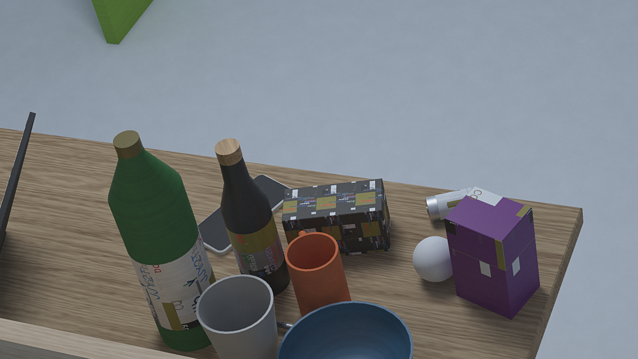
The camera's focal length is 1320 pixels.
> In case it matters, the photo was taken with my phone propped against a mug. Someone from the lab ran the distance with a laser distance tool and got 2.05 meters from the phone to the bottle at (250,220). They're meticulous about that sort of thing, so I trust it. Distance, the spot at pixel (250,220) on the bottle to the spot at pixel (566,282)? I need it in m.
1.43
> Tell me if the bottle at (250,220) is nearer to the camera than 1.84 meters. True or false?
False.
